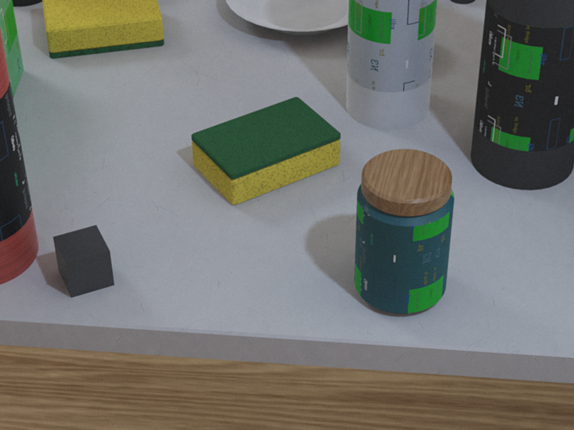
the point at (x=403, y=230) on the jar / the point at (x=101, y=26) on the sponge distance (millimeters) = 466
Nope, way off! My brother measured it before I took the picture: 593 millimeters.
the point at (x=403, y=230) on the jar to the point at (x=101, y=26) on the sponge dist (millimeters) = 593
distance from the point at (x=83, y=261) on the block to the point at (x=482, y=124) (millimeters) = 443
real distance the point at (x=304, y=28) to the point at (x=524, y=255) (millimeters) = 491
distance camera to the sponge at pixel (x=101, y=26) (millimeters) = 1519
